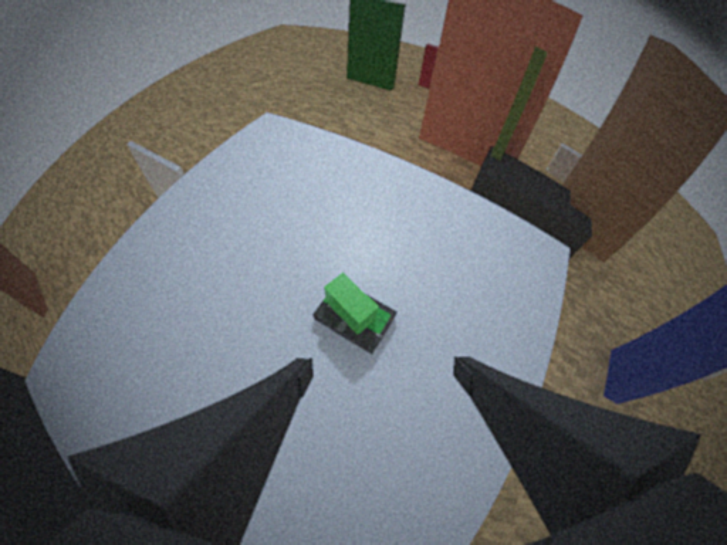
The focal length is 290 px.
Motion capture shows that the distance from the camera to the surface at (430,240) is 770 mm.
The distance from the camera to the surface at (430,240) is 770 mm.
